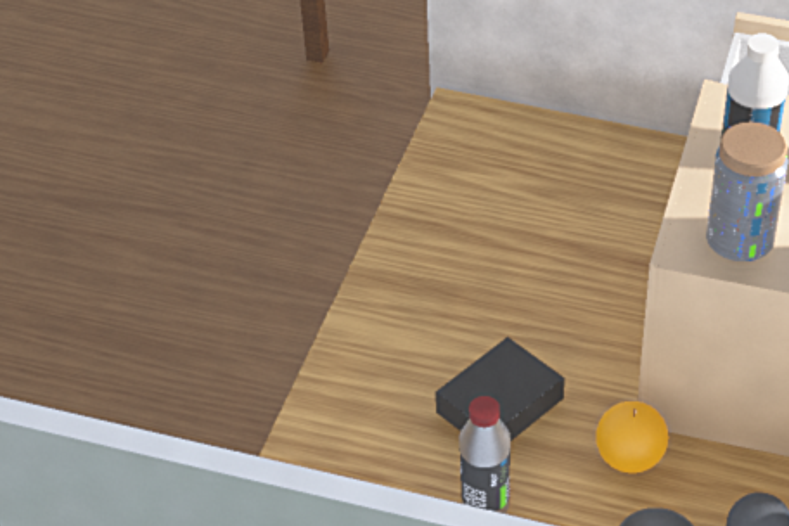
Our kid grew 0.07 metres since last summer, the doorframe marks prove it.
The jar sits 1.69 metres from the camera.
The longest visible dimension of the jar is 0.14 metres.
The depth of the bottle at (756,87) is 1.77 metres.
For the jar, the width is 0.07 metres.
